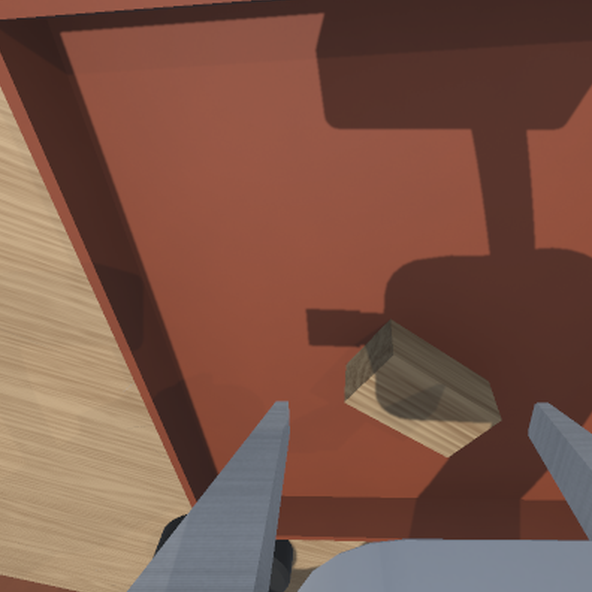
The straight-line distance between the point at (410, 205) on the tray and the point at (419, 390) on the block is 6.7 cm.
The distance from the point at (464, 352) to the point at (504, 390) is 3 cm.
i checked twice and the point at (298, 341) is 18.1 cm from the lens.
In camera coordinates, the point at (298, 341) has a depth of 18.1 cm.
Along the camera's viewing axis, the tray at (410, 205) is 14.5 cm out.
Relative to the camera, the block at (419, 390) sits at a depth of 15.8 cm.
